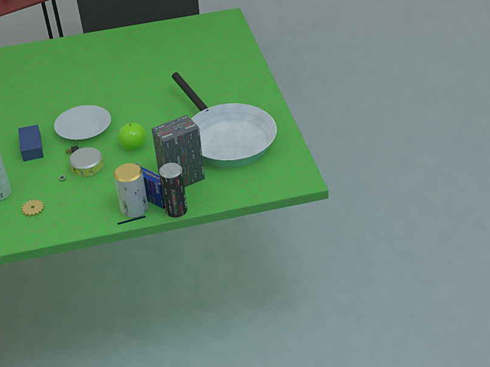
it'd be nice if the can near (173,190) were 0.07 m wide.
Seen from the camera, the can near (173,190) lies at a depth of 1.9 m.
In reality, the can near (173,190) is 0.05 m wide.
